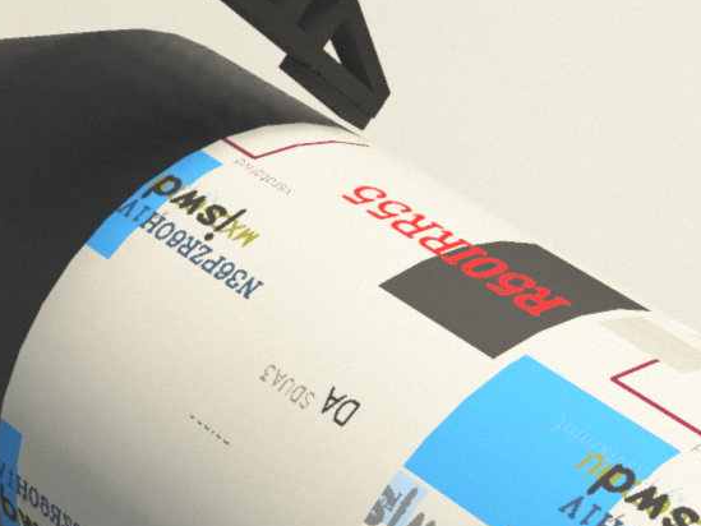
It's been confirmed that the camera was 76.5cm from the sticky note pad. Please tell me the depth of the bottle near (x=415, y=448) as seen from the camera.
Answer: around 28cm
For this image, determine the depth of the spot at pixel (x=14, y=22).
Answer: around 66.7cm
